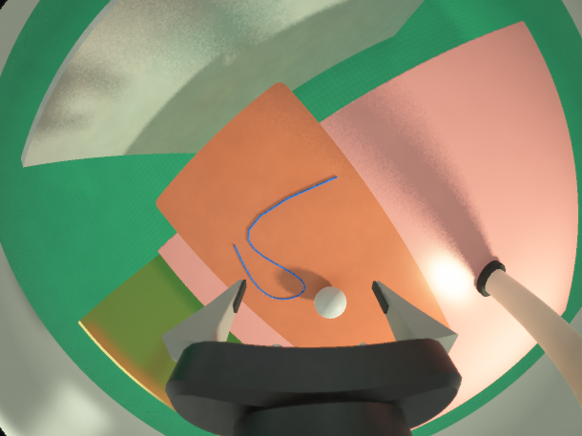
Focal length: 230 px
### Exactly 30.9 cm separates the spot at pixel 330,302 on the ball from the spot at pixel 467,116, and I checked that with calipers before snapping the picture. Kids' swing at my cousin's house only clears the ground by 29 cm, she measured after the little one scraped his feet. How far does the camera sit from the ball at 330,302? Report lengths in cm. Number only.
25.3

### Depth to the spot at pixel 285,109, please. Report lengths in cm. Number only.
23.4

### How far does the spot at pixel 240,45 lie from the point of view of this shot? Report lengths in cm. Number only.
27.7

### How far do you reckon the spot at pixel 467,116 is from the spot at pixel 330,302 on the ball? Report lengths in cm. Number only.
30.9

